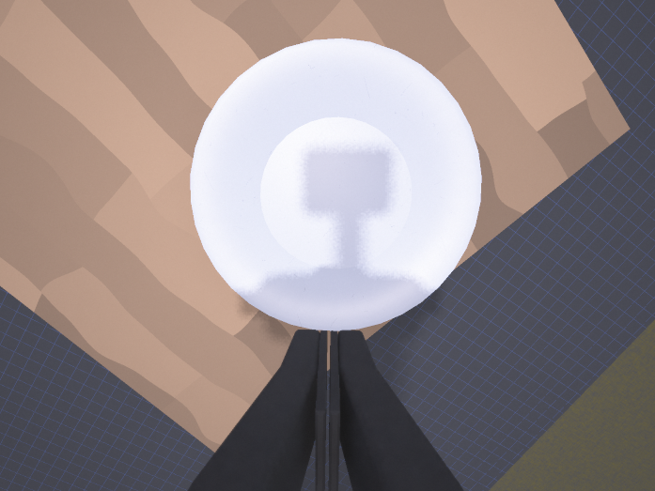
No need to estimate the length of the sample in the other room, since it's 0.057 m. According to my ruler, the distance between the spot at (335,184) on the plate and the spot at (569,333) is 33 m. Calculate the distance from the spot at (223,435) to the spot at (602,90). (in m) 0.3 m
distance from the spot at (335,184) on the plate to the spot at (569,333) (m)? About 0.178 m, going by the photo. Is 33 m a typo?
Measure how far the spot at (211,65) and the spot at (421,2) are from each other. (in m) 0.106 m
